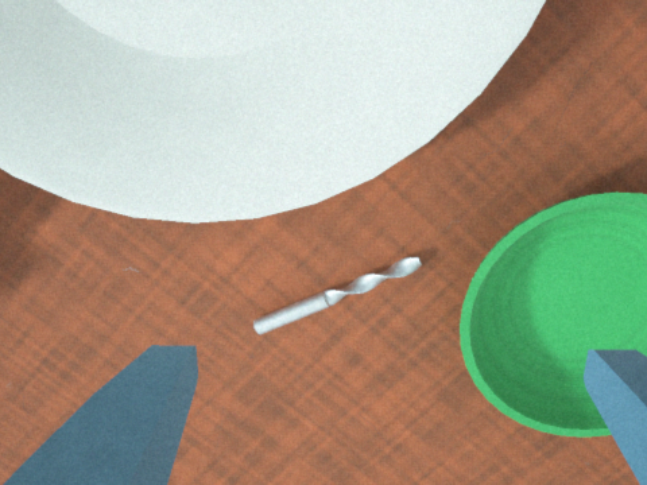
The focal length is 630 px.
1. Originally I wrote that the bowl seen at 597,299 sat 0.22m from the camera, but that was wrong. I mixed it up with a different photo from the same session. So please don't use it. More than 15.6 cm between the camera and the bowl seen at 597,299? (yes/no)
Yes.
